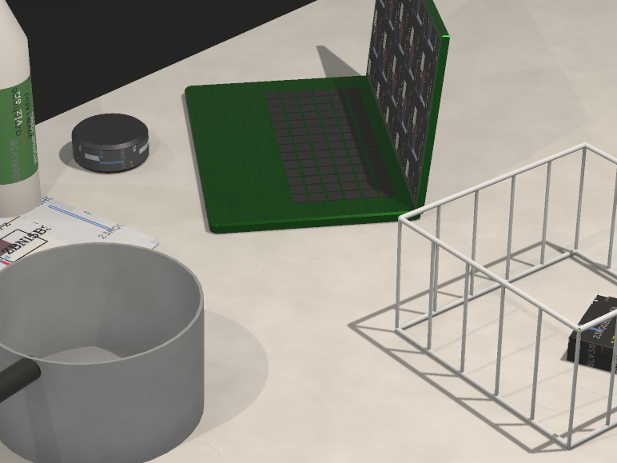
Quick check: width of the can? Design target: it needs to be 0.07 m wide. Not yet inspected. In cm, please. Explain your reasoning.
Distance from the camera ≈ 212.6 cm
Endpoints: (72, 145), (147, 141)
Apparent size = √((147 - 72)² + (145 - 141)²) = 75 px
Focal length ≈ 1920 px
True size = distance from the camera × apparent size / focal length = 212.6 × 75 / 1920 = 8.3 cm
